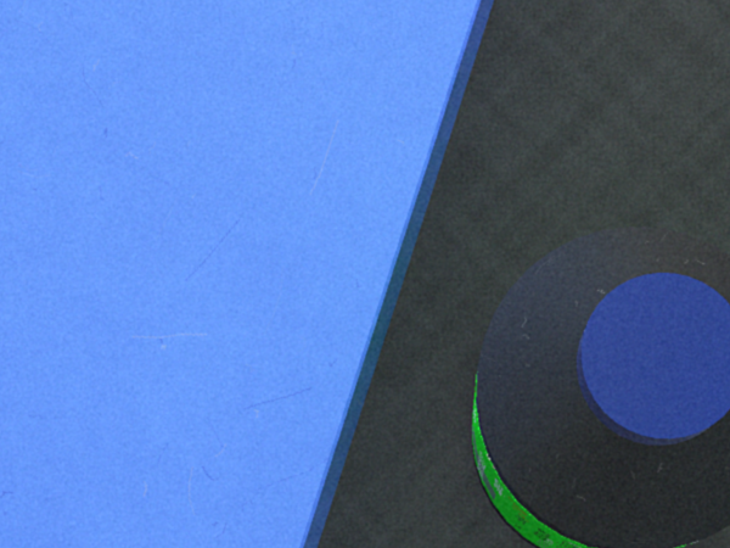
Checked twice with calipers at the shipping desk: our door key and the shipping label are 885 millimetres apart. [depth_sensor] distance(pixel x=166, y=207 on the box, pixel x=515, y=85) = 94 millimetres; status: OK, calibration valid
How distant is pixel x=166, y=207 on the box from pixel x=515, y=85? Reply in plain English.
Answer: According to the information above, 94 millimetres.
